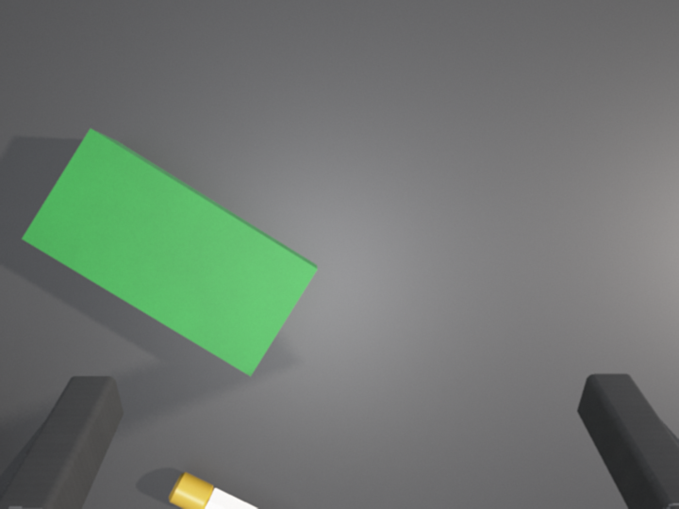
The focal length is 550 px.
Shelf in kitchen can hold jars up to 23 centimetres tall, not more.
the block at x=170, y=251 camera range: 15 centimetres
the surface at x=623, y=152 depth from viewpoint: 18 centimetres
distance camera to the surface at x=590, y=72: 18 centimetres
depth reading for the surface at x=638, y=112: 18 centimetres
